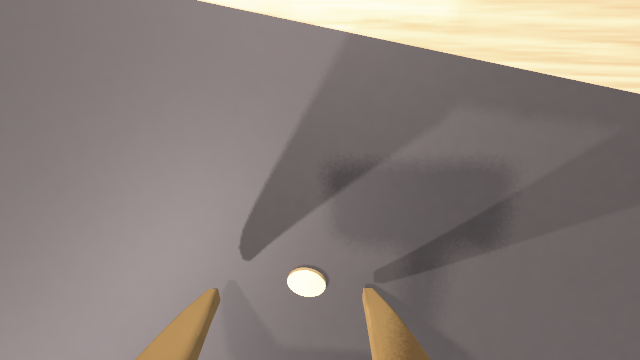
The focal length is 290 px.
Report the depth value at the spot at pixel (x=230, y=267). 5.5 in
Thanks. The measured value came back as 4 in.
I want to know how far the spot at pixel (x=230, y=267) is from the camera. 4 in
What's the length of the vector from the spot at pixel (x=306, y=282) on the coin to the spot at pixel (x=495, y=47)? 3.2 in
